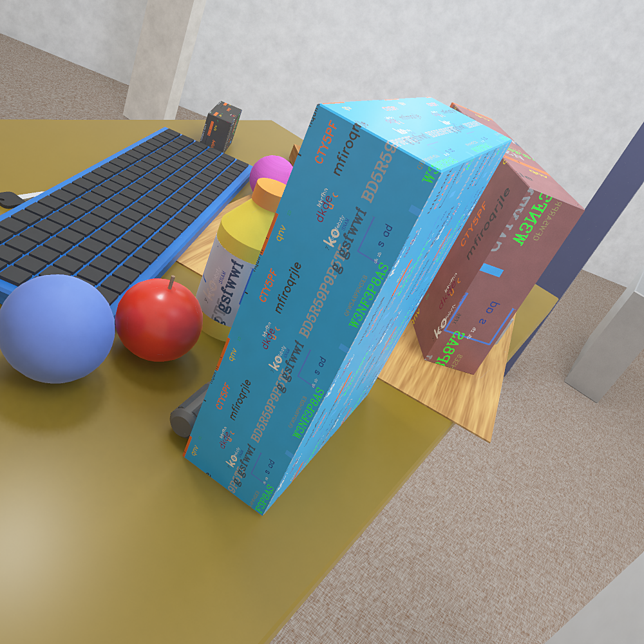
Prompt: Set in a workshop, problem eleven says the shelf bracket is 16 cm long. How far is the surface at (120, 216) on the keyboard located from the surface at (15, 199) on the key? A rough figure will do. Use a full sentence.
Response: Between the surface at (120, 216) on the keyboard and the surface at (15, 199) on the key, the distance is 9 cm.

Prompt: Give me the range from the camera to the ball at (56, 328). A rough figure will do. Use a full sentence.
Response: The depth of the ball at (56, 328) is 34 cm.

